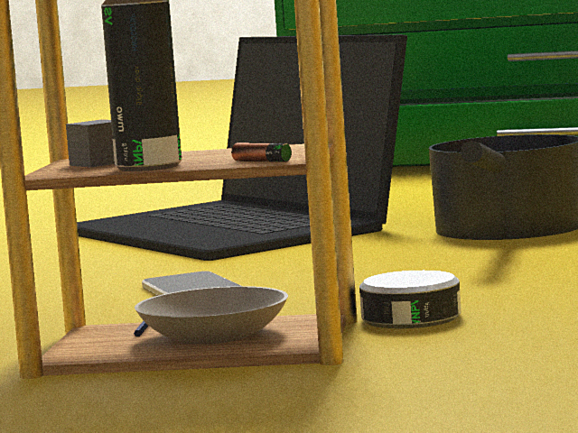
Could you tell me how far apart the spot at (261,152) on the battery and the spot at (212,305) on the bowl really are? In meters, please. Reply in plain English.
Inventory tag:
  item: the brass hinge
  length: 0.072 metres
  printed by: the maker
~0.19 metres
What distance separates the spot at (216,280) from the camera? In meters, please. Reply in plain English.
About 1.69 metres.
